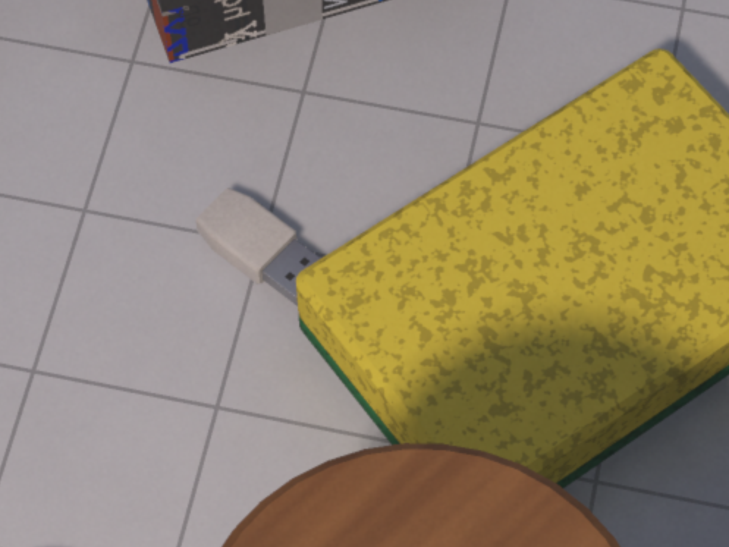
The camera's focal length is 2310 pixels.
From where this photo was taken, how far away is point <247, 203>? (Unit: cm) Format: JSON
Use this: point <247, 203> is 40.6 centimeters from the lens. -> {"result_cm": 40.6}
